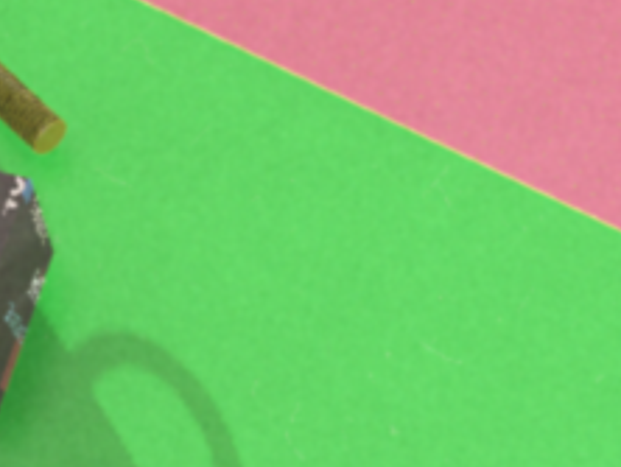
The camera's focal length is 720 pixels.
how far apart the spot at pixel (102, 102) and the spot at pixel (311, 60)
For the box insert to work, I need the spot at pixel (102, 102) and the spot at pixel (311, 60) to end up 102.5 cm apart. Between the spot at pixel (102, 102) and the spot at pixel (311, 60), the distance is 123.1 cm.
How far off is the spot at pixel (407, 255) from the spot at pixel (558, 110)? The straight-line distance between the spot at pixel (558, 110) and the spot at pixel (407, 255) is 135.5 cm.
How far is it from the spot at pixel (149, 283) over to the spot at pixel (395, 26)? Measured in 3D, the distance from the spot at pixel (149, 283) to the spot at pixel (395, 26) is 140.2 cm.
